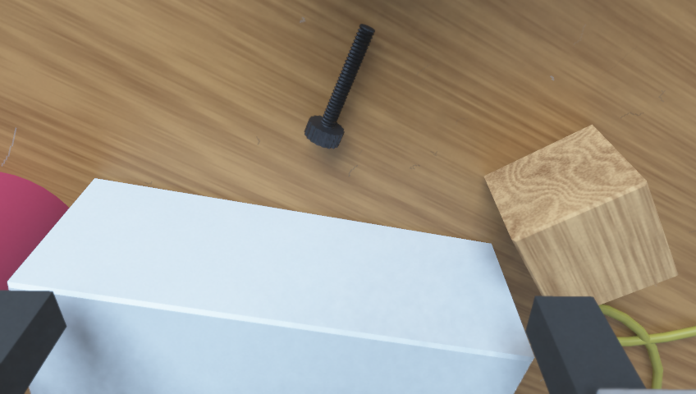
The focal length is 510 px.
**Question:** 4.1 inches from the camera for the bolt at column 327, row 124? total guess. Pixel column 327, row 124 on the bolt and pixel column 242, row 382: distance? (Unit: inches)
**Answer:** 2.6 inches

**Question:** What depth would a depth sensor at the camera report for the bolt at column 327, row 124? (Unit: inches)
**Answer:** 5.1 inches

